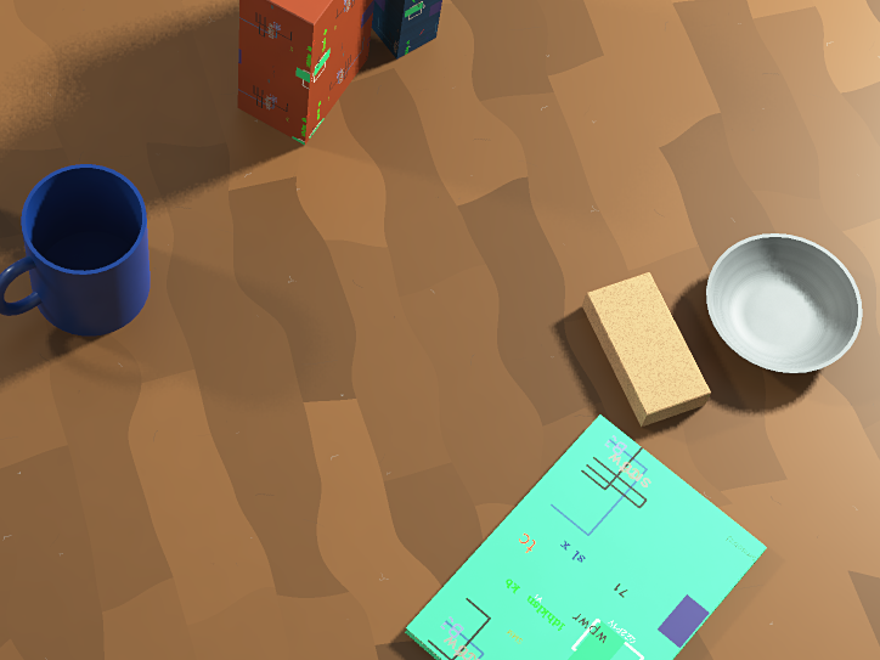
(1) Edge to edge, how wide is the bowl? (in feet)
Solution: Roughly 0.4 ft
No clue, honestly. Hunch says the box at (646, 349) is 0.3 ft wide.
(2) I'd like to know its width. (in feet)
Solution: Roughly 0.2 ft
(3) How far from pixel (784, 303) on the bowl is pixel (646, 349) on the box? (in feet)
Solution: Roughly 0.4 ft
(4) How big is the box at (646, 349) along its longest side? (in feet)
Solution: Roughly 0.4 ft
